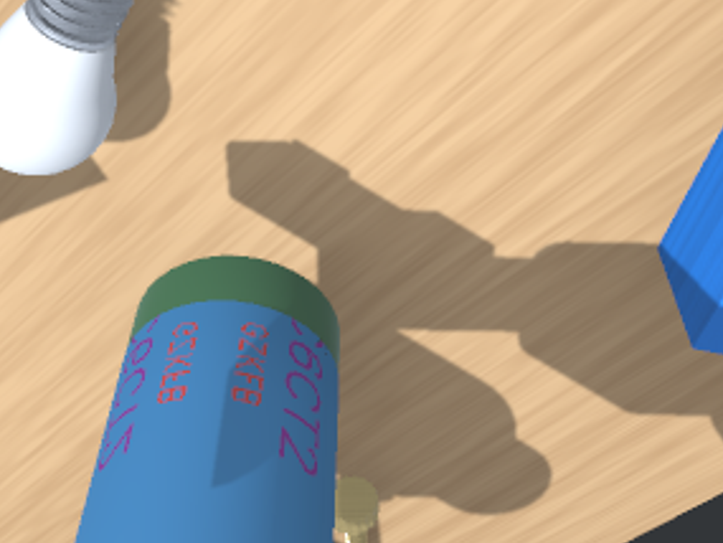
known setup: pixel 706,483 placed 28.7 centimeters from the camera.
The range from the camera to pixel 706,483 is 28.7 centimeters.
